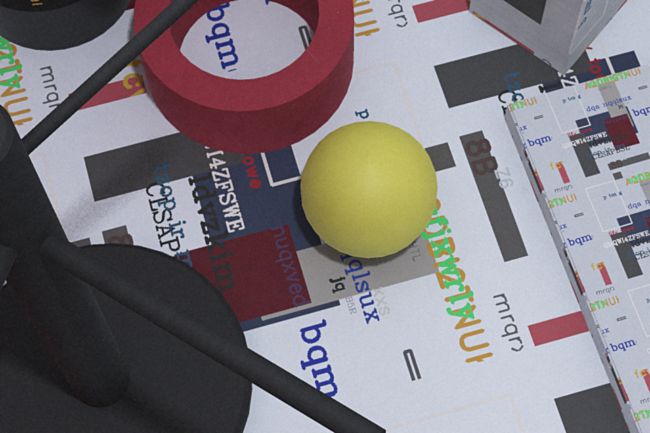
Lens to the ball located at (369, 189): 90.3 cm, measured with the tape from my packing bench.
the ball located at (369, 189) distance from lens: 90.3 cm
